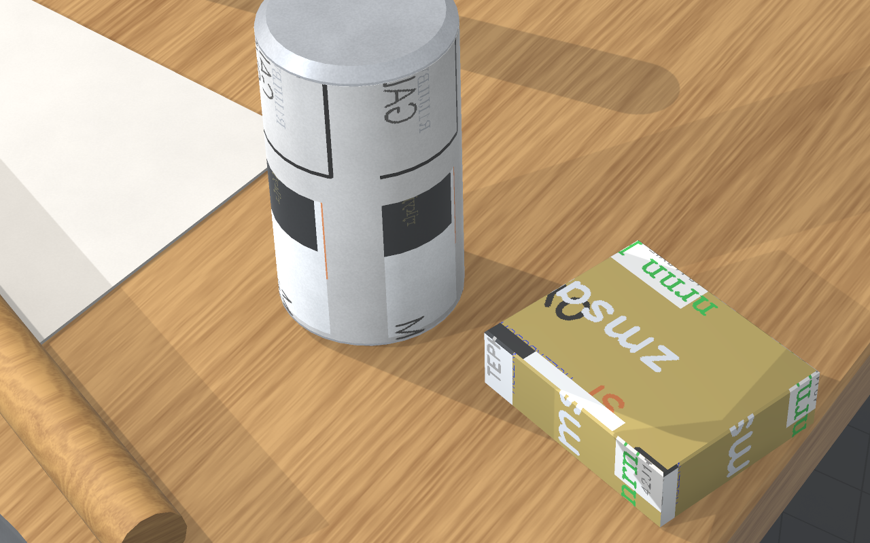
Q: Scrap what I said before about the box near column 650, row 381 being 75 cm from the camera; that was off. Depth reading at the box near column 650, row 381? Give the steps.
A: Real size ≈ 9.0 cm
Opposite edges: (550, 292), (754, 462)
Apparent size = √((754 − 550)² + (462 − 292)²) = 266 px
Focal length ≈ 2290 px
Depth = focal length × real size / apparent size = 2290 × 9.0 / 266 = 77.5 cm
